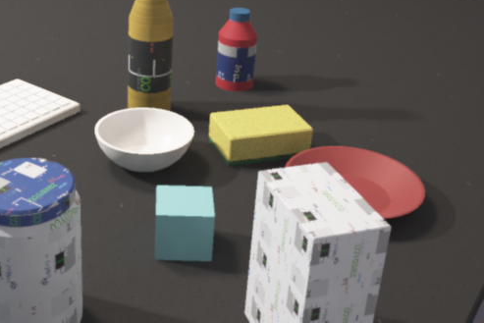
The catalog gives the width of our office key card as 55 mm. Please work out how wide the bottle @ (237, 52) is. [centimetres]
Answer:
5.6
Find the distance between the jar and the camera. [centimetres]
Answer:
53.3
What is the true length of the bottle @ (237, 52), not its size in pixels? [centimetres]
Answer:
12.5
